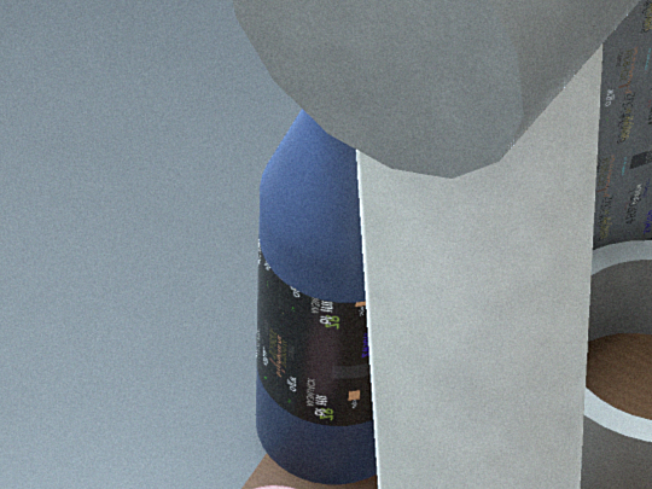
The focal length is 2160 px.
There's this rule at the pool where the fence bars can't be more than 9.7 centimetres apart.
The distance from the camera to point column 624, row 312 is 86.3 centimetres.
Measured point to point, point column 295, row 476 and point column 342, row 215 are 15.5 centimetres apart.
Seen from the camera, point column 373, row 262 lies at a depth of 42 centimetres.
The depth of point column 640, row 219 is 84.9 centimetres.
